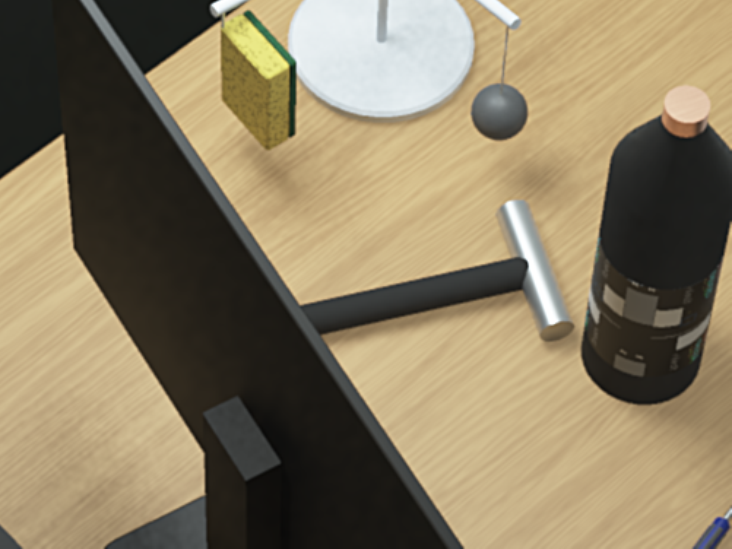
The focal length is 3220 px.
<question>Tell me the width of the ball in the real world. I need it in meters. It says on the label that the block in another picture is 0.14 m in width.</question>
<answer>Roughly 0.04 m</answer>
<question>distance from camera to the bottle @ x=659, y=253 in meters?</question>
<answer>Roughly 2.17 m</answer>
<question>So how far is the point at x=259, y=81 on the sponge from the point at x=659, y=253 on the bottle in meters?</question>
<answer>Roughly 0.34 m</answer>
